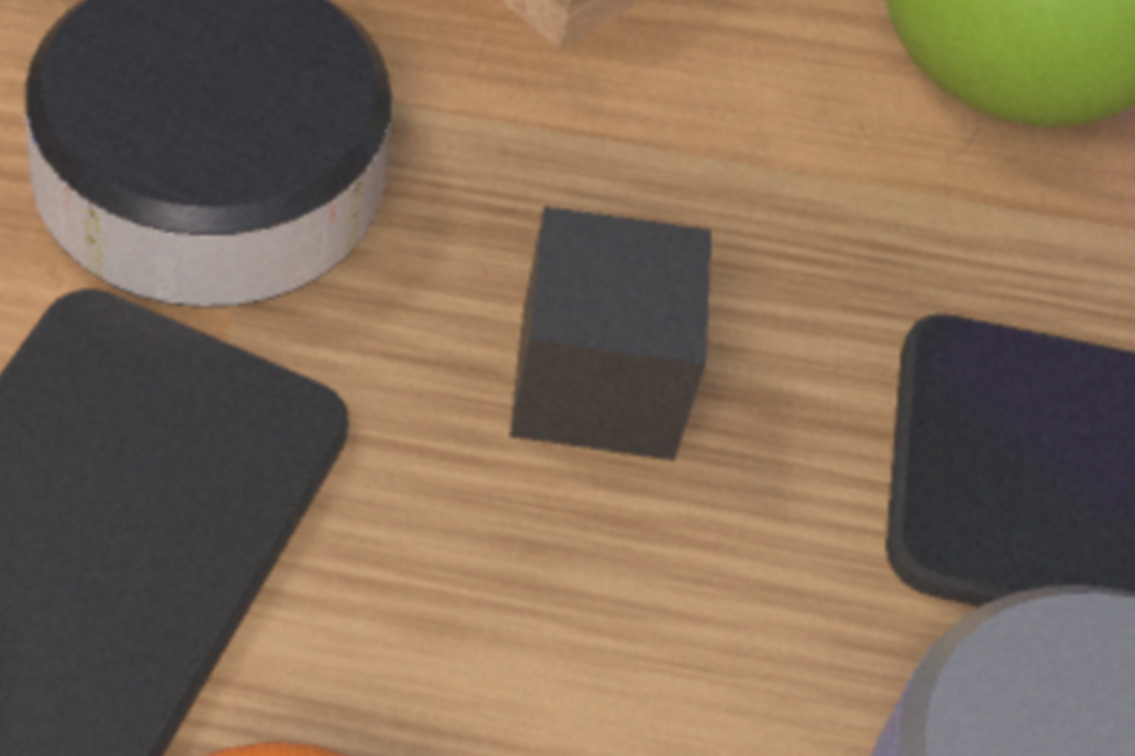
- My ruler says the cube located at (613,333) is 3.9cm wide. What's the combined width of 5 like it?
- That would be 19.5cm.
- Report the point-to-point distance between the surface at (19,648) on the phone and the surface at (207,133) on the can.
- Straight line: 12.6cm.
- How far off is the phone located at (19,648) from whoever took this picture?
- That's 44.2cm.
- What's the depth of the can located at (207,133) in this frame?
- That's 49.3cm.
